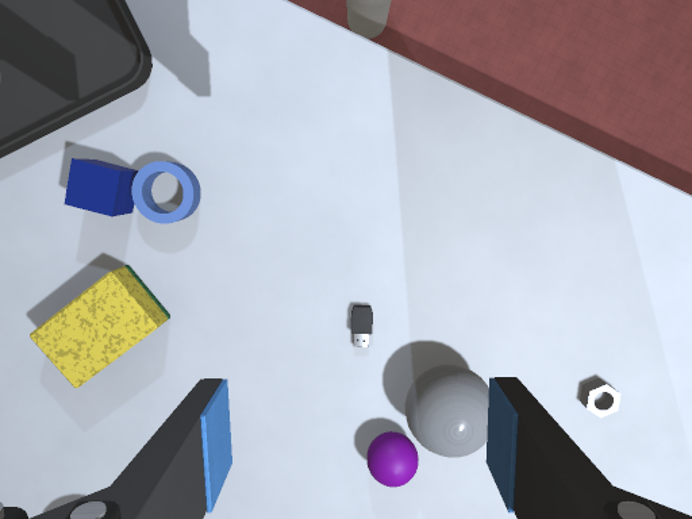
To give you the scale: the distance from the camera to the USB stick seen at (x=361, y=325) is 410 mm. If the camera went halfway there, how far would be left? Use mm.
205 mm
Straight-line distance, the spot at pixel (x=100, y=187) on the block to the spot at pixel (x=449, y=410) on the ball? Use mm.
about 301 mm
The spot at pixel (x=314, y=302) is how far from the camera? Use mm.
about 416 mm
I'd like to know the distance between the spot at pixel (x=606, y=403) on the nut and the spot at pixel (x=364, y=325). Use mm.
about 214 mm
